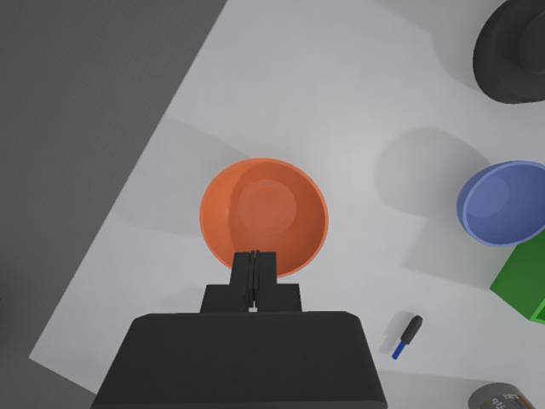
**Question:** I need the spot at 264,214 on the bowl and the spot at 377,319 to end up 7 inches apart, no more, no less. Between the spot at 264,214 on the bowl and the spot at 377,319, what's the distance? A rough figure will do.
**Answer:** 8 inches.

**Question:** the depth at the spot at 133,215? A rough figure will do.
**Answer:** 11 inches.

